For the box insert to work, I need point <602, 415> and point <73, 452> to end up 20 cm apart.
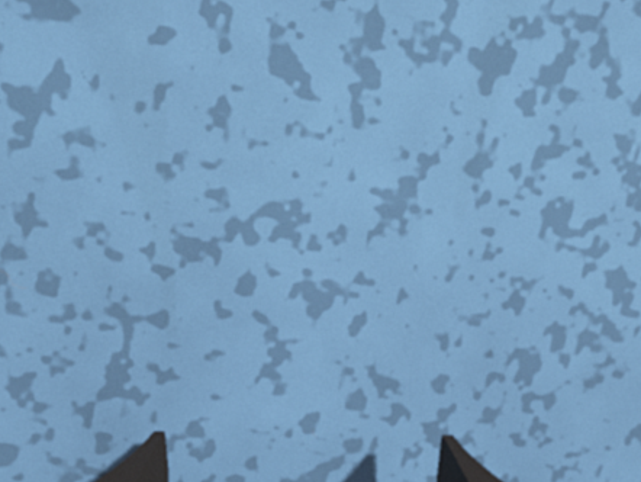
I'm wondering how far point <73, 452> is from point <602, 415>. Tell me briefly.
Close to 18.4 cm.
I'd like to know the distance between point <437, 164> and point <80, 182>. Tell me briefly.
I'd say 10.6 cm.
